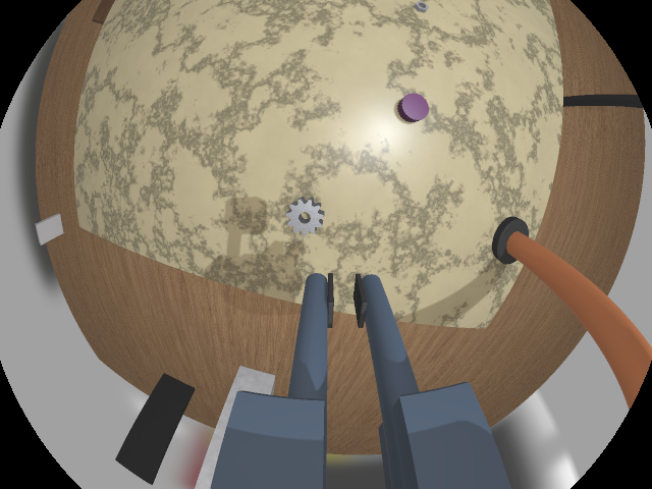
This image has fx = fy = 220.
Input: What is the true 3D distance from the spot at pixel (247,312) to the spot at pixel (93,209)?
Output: 41.1 inches.
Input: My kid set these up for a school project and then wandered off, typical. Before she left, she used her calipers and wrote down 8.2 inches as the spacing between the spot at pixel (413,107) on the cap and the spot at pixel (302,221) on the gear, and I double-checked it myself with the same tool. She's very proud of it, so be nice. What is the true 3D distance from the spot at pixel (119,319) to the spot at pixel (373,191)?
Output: 104.2 inches.
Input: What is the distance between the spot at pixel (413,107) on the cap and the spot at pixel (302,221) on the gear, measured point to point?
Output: 8.2 inches.
